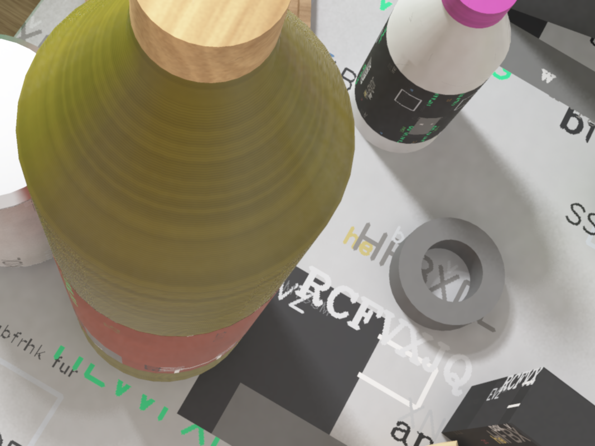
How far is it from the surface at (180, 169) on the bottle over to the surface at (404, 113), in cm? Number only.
26.9
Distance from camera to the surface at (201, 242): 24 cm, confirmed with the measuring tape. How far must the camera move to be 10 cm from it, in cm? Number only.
14
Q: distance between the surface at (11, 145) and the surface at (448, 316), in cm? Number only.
24.7
